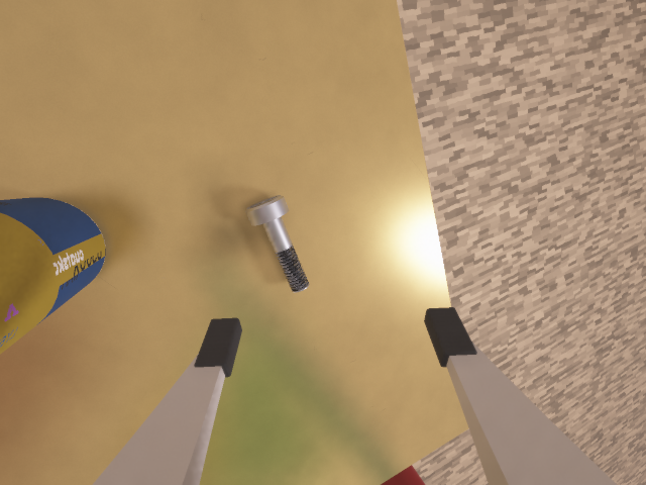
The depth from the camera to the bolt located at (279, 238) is 227 mm.
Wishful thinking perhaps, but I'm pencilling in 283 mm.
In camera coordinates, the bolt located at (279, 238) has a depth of 227 mm.
